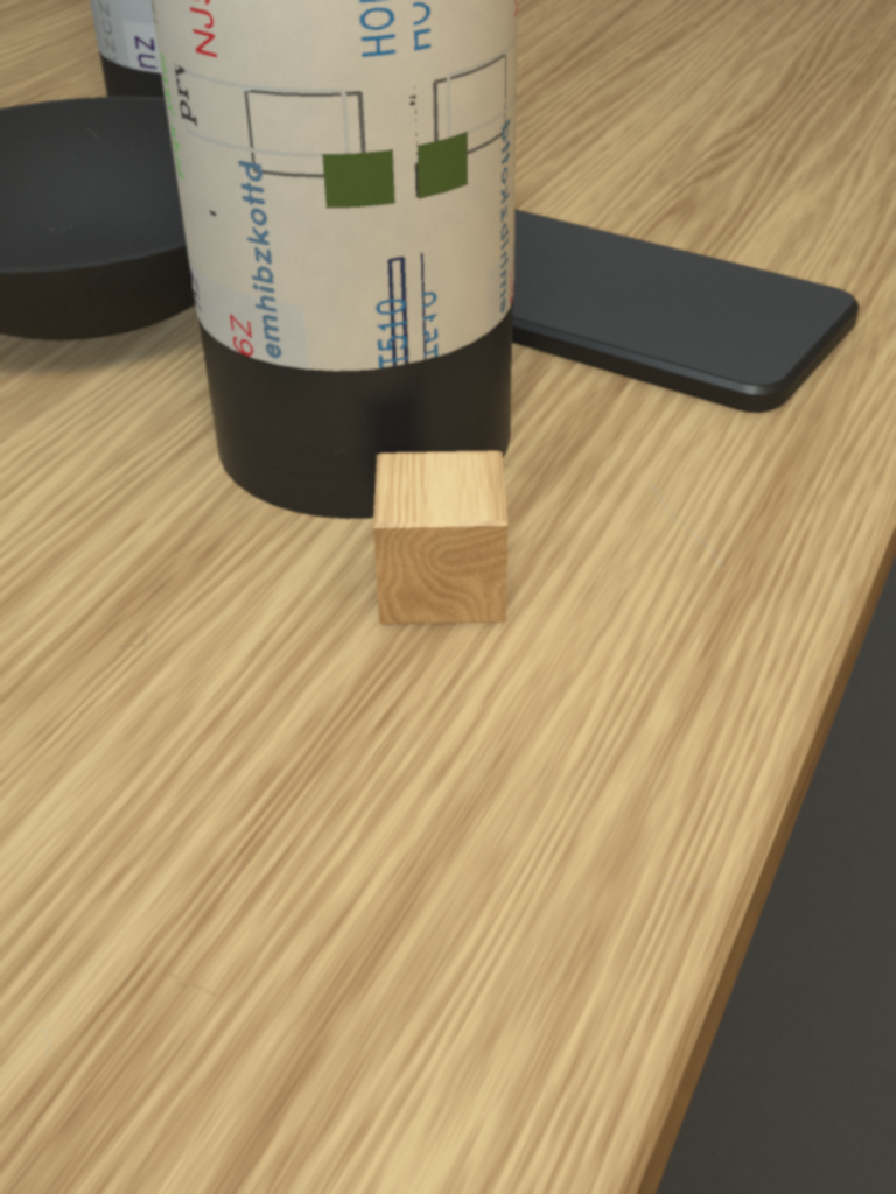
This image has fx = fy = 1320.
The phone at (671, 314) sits 37.6 cm from the camera.
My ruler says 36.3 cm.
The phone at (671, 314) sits 36.3 cm from the camera.
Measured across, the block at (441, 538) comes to 2.6 cm.
